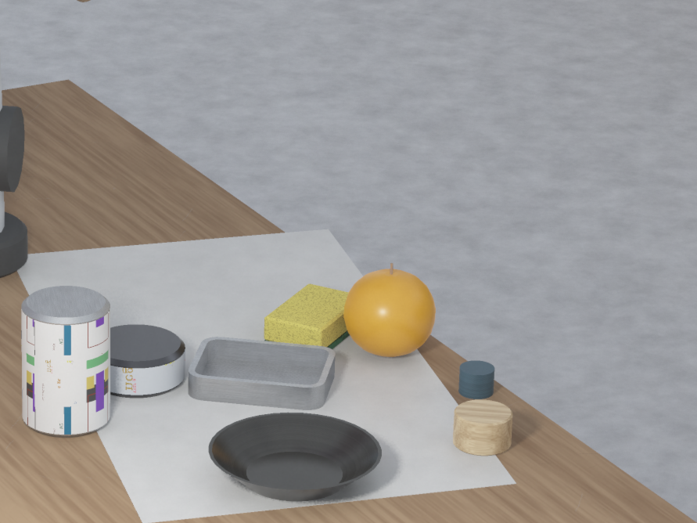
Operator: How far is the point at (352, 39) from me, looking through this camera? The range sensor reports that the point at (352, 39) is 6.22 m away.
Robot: 6.22 m.
